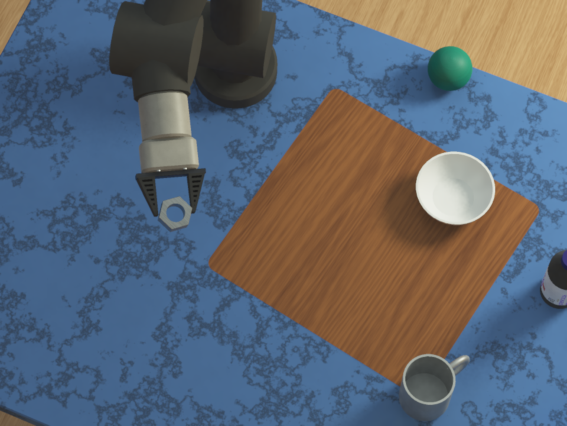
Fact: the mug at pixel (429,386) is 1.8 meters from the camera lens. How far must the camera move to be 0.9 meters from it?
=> That would be 0.9 meters.
